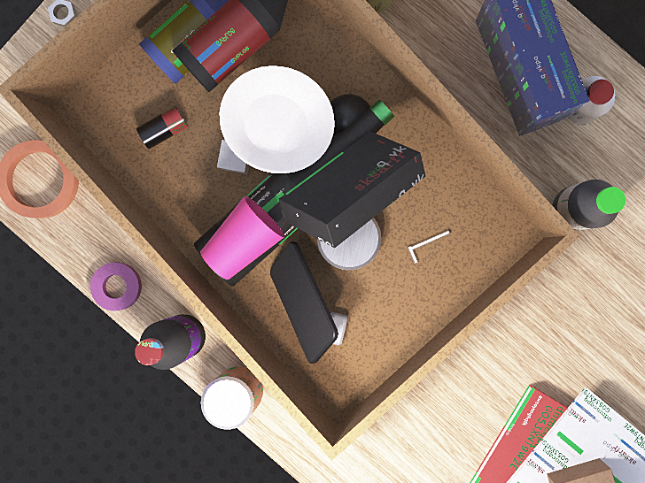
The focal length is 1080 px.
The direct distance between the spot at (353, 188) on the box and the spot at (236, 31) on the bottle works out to 0.25m.
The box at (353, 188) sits 1.29m from the camera.
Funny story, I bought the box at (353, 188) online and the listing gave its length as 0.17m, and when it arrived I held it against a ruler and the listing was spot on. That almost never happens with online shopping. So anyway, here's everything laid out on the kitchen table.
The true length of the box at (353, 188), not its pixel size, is 0.17m.
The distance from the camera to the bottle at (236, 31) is 1.36m.
